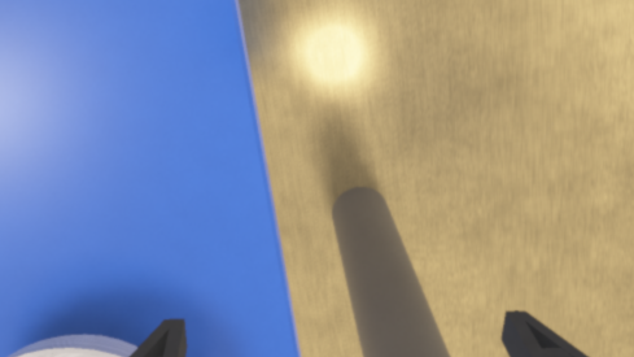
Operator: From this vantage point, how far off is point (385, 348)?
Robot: The depth of point (385, 348) is 688 mm.
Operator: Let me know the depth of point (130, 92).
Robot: The range from the camera to point (130, 92) is 319 mm.
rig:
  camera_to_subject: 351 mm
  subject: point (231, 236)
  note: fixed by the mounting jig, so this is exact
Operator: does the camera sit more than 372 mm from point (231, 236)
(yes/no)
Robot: No.
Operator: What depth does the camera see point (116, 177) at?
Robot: The camera sees point (116, 177) at a depth of 334 mm.
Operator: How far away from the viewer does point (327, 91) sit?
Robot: Point (327, 91) sits 996 mm from the camera.
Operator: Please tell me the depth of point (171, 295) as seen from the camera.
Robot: The distance from the camera to point (171, 295) is 362 mm.
